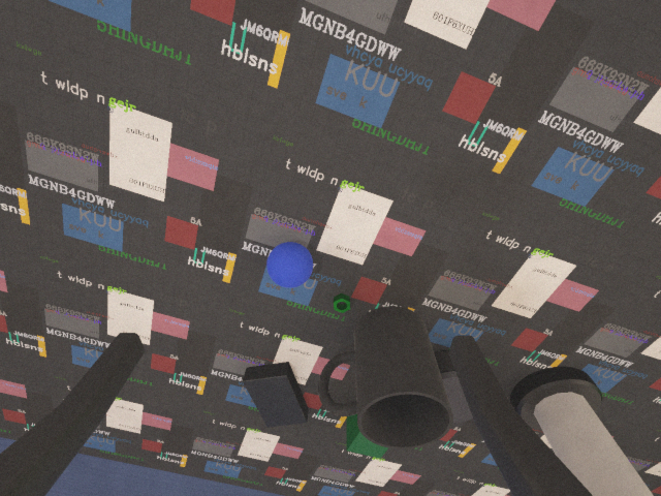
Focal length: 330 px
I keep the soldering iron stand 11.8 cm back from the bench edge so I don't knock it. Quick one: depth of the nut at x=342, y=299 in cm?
31.7 cm, roughly.
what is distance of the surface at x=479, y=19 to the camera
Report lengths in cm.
21.1 cm or so.
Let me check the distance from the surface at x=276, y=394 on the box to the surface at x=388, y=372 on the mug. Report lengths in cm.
Around 16.7 cm, point to point.
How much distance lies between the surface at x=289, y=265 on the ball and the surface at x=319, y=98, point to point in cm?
About 12.7 cm, straight-line.
